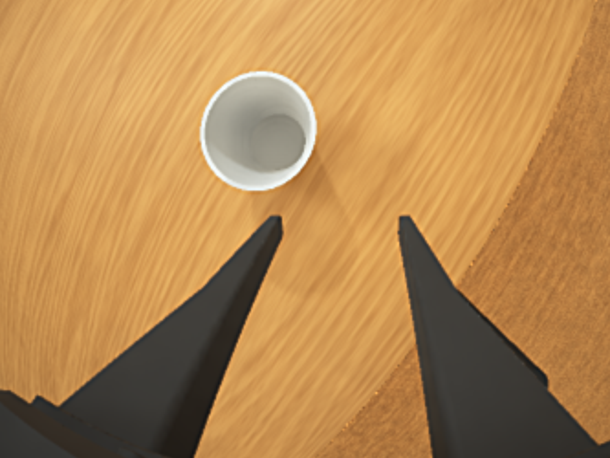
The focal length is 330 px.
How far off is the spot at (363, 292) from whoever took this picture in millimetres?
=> Approx. 302 millimetres
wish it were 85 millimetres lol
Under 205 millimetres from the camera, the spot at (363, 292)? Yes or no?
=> No
